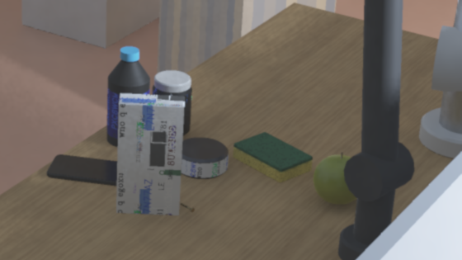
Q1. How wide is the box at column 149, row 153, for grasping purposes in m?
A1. 0.09

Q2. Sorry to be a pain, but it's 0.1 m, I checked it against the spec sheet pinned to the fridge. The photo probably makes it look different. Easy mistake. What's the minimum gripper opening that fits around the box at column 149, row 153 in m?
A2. 0.1

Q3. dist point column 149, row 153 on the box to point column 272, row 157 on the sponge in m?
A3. 0.28

